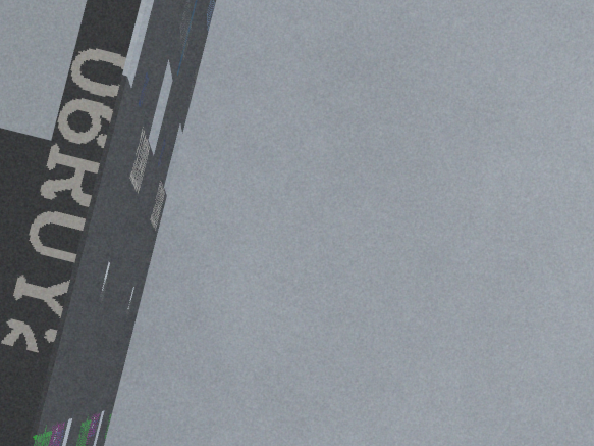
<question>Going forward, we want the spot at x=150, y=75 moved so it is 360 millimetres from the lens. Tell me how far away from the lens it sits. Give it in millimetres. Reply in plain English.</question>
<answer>Relative to the camera, the spot at x=150, y=75 sits at a depth of 516 millimetres.</answer>
